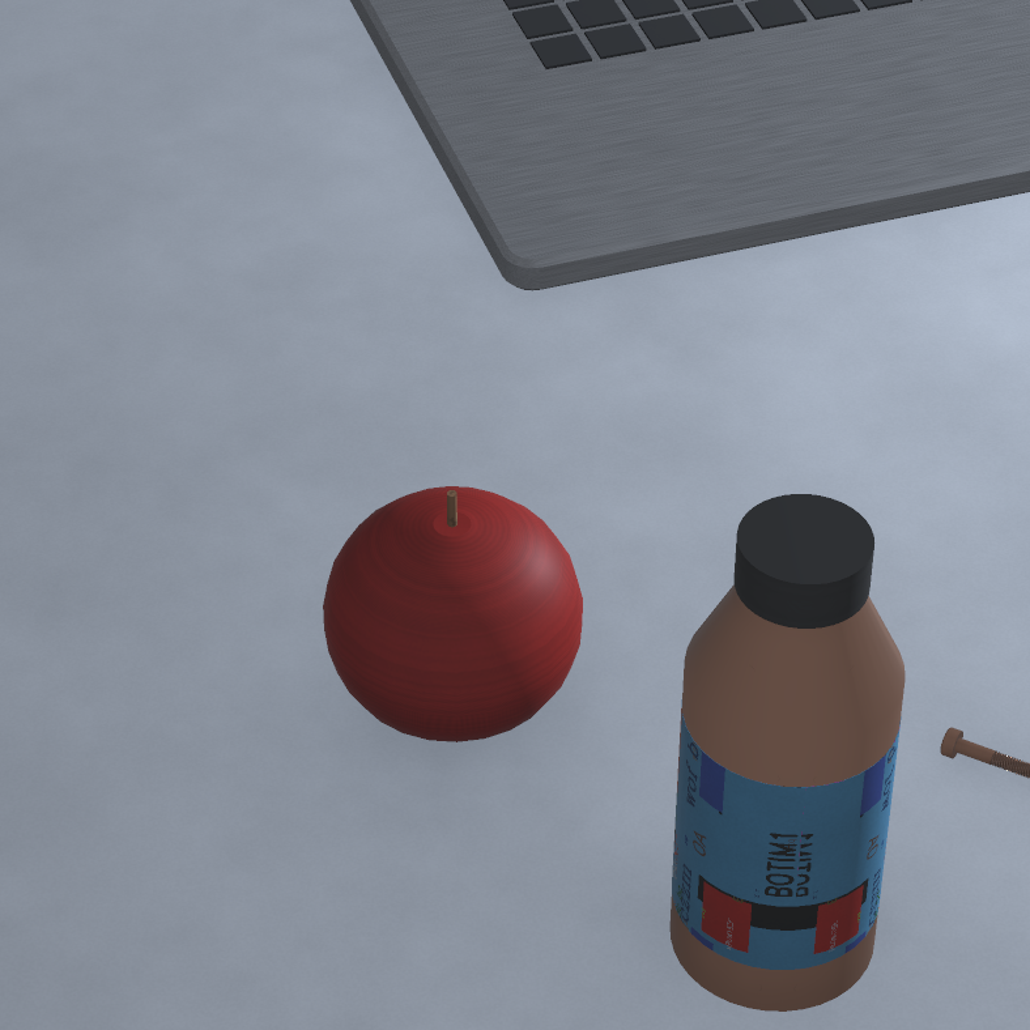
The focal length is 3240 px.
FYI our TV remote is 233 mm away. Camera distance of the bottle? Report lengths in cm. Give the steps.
True size ≈ 4.9 cm
Edge pixels: (679, 740), (894, 764)
Apparent size = sqrt((894 - 679)^2 + (764 - 740)^2) = 216 px
Depth = focal length * true size / apparent size = 3240 * 4.9 / 216 = 73.5 cm
